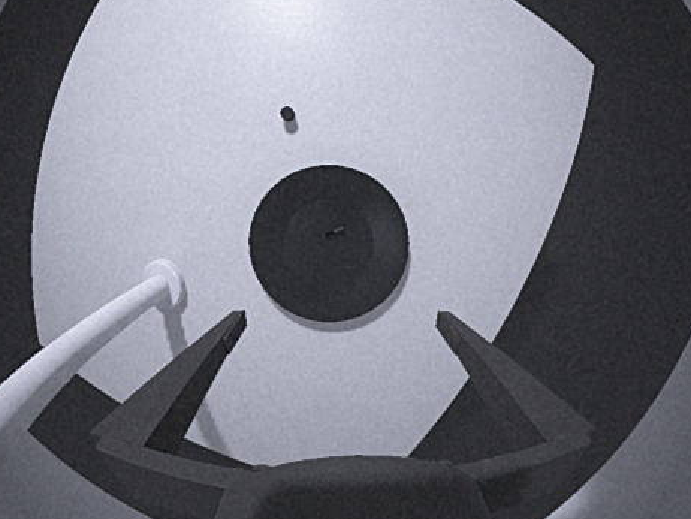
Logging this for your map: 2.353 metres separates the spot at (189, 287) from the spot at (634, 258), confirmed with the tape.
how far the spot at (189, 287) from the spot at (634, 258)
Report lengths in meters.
2.353 m.

